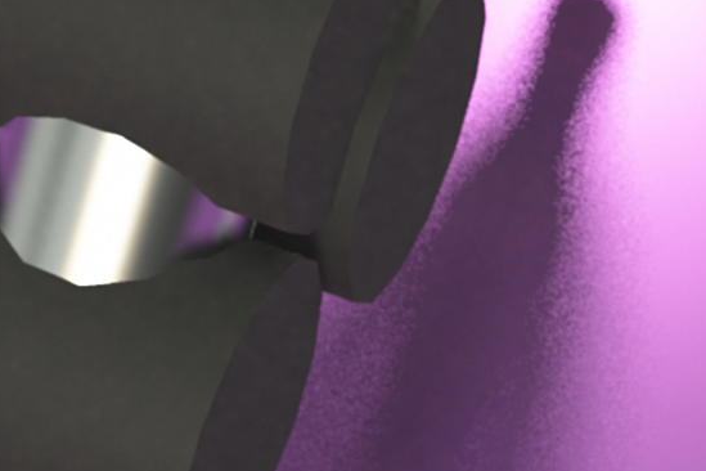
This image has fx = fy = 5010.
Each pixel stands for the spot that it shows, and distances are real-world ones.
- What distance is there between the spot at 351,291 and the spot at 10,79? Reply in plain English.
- Straight-line distance, the spot at 351,291 to the spot at 10,79: 0.4 feet.
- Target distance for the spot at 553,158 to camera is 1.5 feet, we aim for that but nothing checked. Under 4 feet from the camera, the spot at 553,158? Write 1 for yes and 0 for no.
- 0
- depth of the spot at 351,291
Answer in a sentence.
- The spot at 351,291 has a depth from the camera of 4.9 feet.
